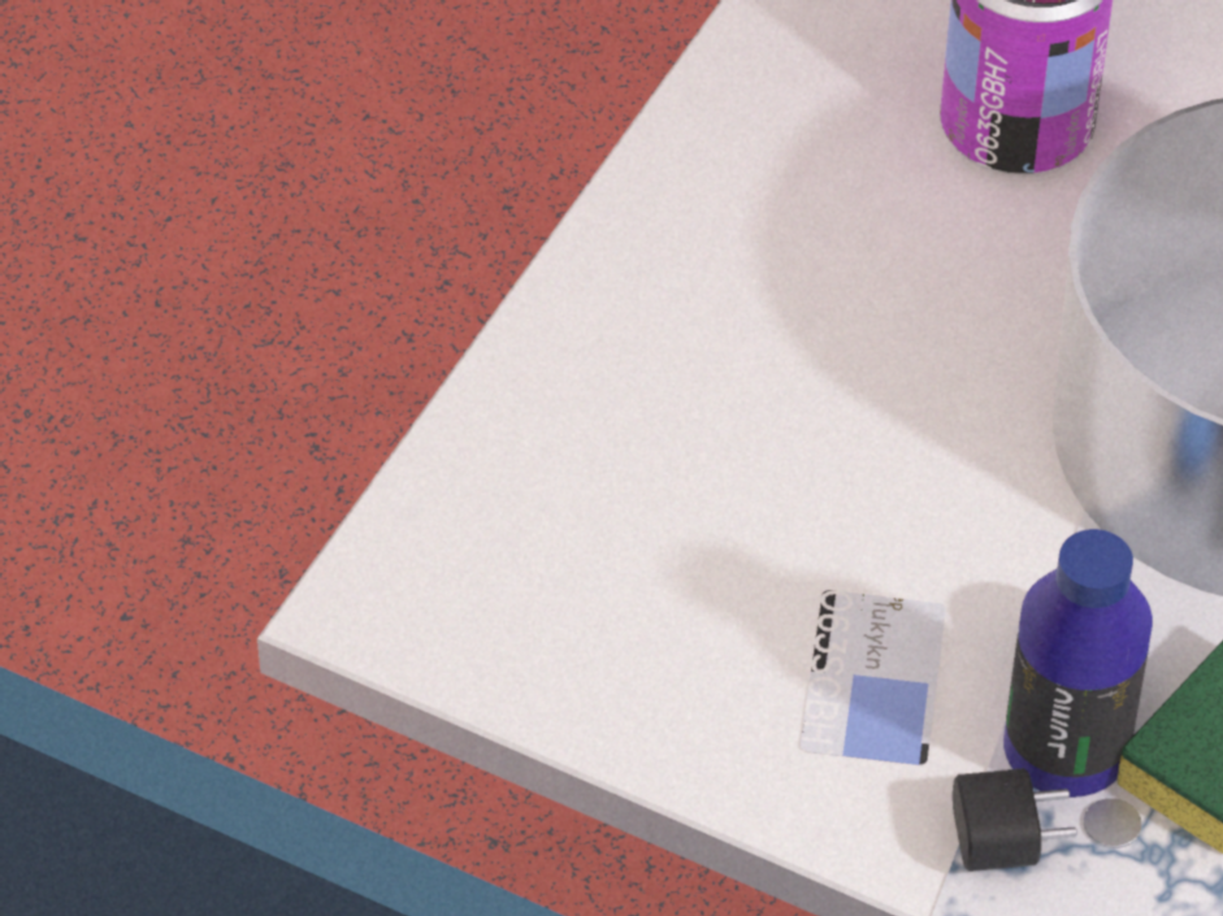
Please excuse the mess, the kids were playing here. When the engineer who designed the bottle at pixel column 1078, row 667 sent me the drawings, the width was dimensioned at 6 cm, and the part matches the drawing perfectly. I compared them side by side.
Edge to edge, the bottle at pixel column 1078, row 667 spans 6 cm.
